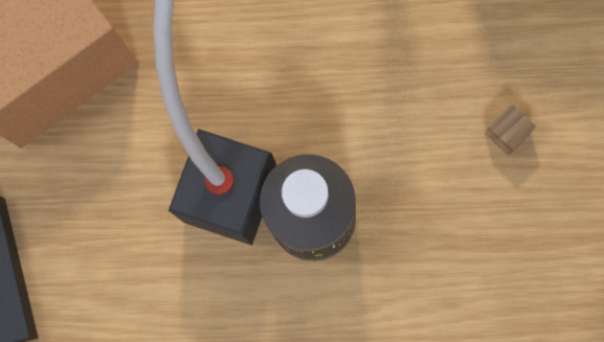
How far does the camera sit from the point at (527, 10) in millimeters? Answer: 843
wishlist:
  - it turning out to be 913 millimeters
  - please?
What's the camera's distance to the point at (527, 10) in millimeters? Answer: 843
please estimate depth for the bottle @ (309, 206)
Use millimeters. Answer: 686
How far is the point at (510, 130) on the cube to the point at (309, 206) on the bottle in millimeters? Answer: 200
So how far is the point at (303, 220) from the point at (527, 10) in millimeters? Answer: 280
